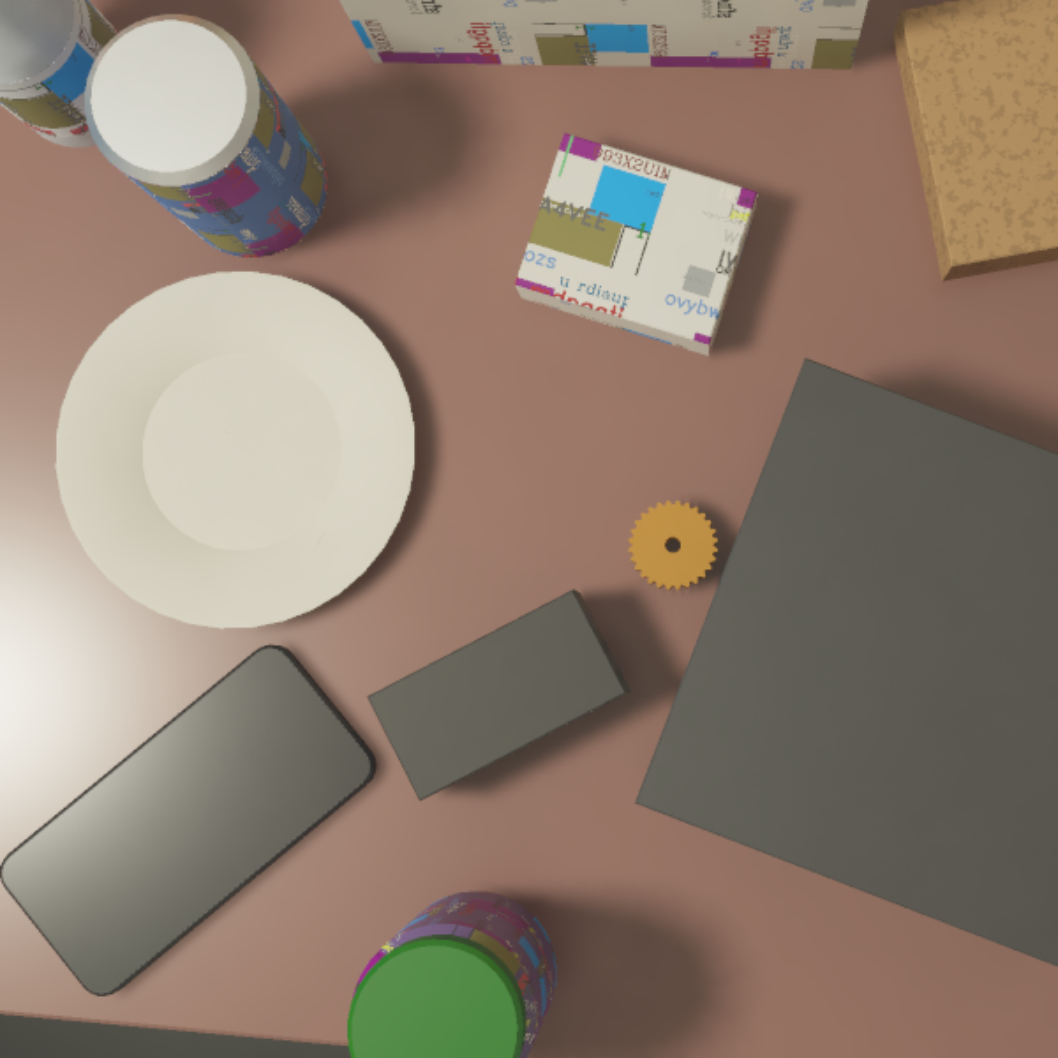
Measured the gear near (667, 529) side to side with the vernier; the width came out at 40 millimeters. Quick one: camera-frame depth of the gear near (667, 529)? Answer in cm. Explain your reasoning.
Actual span ≈ 4.0 cm (given)
Edge pixels: (633, 545), (713, 545)
Span in pixels = 713 − 633 = 80 px
Focal length ≈ 1670 px
Distance = focal length × actual span ÷ span in pixels = 1670 × 4.0 ÷ 80 = 83.5 cm
